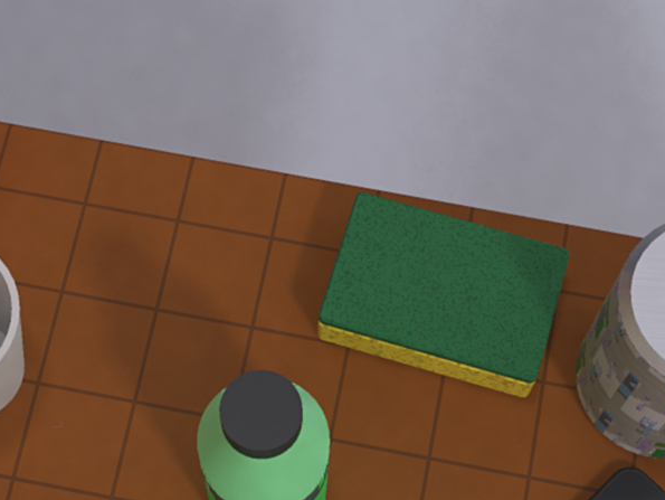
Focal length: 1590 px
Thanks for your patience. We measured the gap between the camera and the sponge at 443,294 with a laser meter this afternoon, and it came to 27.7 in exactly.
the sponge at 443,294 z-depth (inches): 27.7
